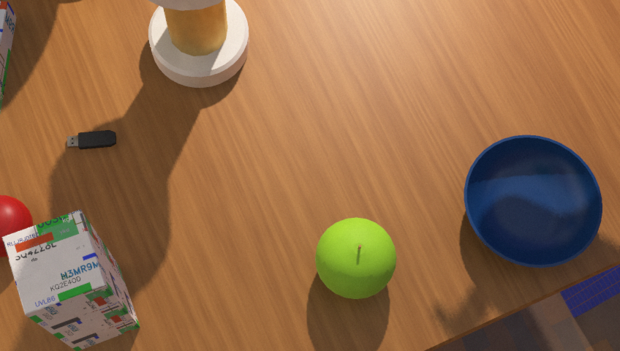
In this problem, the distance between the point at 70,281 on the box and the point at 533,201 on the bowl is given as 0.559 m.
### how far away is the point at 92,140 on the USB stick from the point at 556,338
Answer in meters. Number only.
1.217

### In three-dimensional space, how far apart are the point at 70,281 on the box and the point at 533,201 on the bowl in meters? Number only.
0.559

